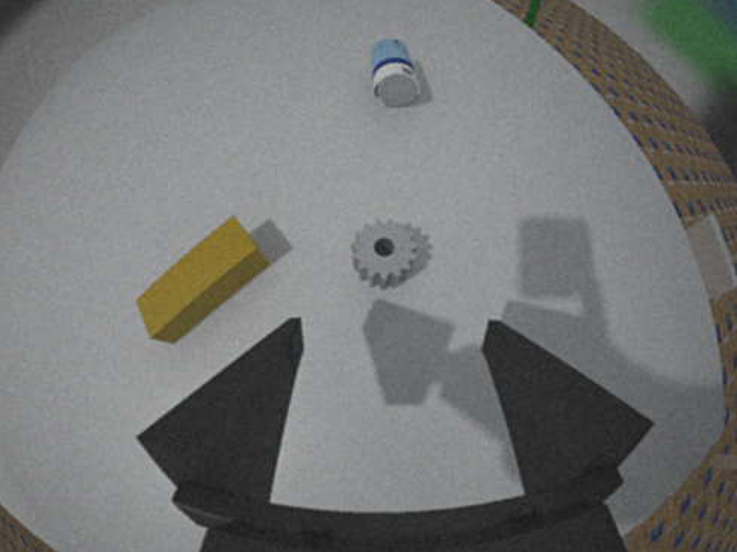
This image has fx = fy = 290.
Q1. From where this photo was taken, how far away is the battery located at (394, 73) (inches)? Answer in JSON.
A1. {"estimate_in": 6.5}

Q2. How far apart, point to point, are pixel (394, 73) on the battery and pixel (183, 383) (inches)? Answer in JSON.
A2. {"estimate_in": 9.2}

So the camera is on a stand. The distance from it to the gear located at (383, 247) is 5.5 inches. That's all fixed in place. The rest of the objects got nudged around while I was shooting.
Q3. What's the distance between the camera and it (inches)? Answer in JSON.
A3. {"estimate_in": 5.5}

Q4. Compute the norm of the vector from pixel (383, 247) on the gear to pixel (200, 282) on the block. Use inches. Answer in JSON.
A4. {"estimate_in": 3.5}

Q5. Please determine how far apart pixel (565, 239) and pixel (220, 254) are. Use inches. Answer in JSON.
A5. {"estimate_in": 7.5}

